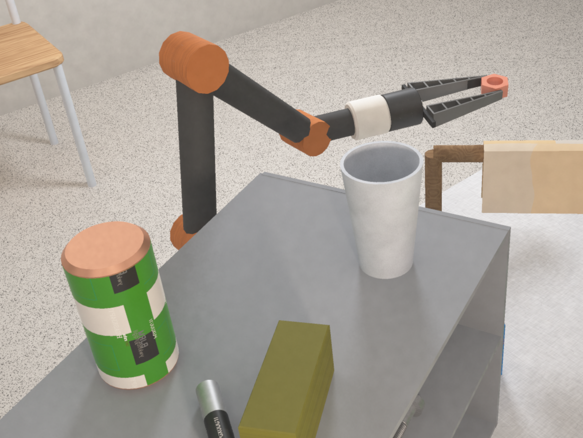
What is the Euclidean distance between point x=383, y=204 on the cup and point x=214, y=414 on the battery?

0.22 m

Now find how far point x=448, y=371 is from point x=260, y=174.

0.29 m

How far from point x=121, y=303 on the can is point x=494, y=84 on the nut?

0.82 m

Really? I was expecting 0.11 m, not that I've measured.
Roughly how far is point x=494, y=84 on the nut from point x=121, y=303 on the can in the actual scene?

0.82 m

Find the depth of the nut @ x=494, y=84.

1.22 m

